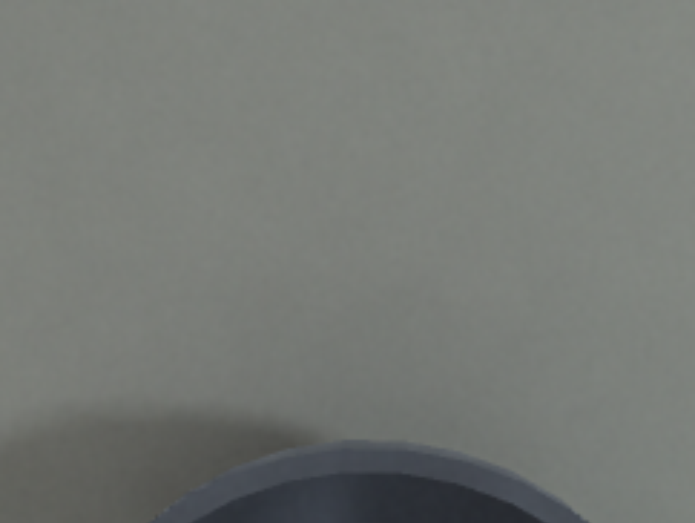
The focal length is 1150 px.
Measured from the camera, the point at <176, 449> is 176 mm away.
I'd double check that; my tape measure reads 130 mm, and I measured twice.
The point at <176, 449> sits 130 mm from the camera.
